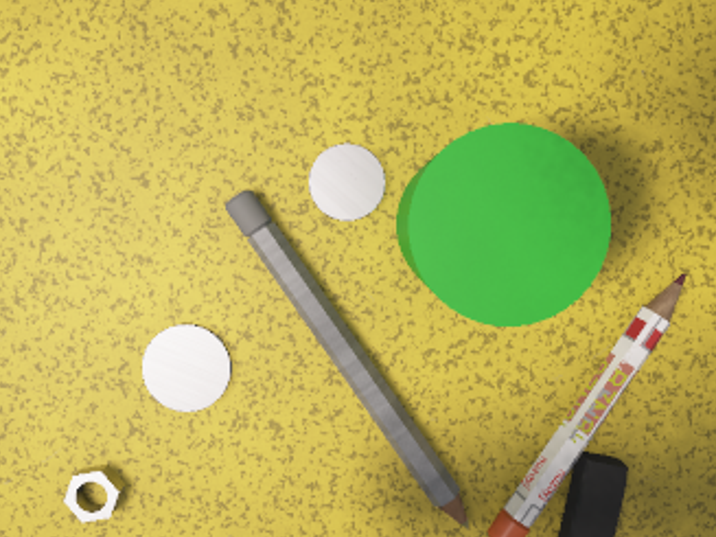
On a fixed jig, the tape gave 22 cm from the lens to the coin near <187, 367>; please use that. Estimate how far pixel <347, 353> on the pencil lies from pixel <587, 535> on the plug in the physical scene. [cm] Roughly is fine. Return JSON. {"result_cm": 8}
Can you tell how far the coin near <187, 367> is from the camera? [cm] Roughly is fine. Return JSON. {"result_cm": 22}
